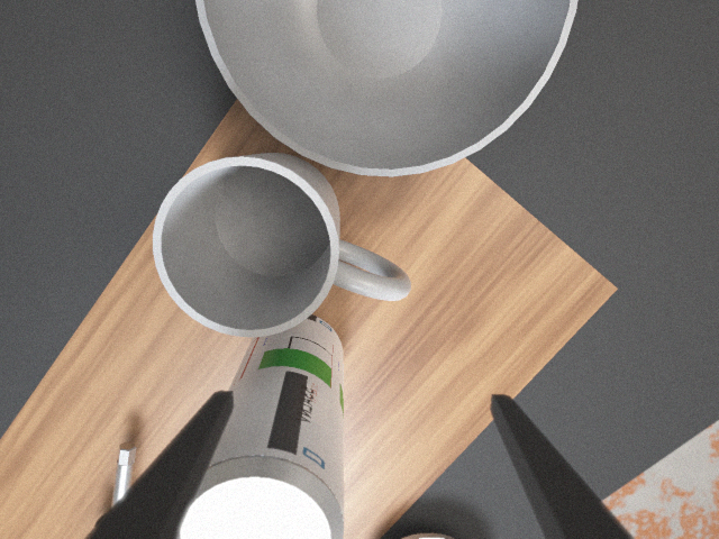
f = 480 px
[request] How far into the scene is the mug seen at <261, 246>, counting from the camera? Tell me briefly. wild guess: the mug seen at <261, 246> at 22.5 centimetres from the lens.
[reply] 25.3 centimetres from the camera.
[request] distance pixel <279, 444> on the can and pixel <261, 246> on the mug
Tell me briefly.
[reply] Roughly 12.7 centimetres in a straight line.
